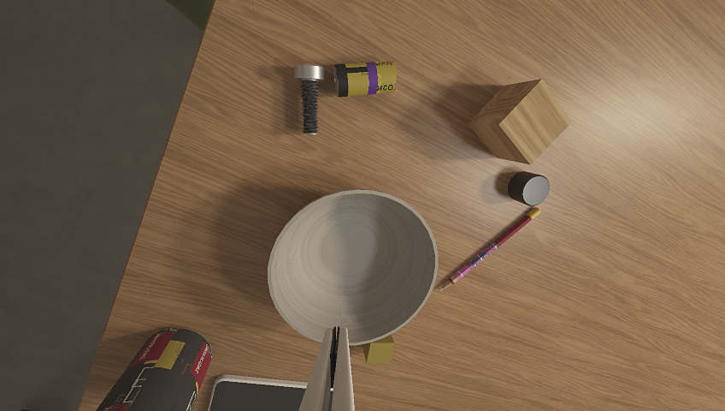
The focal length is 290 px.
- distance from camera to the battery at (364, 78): 24 cm
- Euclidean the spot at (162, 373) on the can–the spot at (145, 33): 104 cm
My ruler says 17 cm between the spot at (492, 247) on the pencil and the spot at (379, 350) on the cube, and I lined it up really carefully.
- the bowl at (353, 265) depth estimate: 31 cm
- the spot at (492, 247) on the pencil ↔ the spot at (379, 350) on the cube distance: 17 cm
